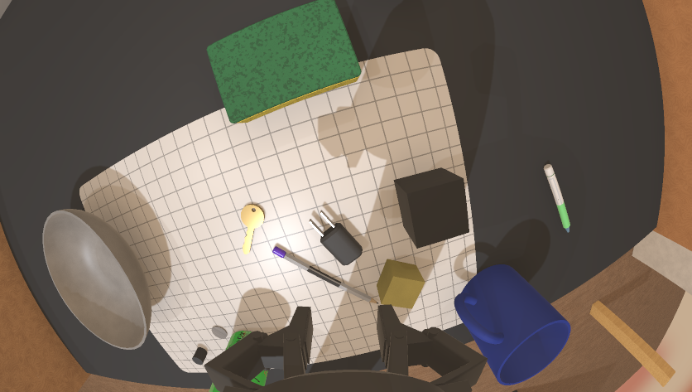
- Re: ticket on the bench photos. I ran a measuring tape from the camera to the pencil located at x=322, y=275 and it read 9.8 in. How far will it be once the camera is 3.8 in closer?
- That comes to 6 in.
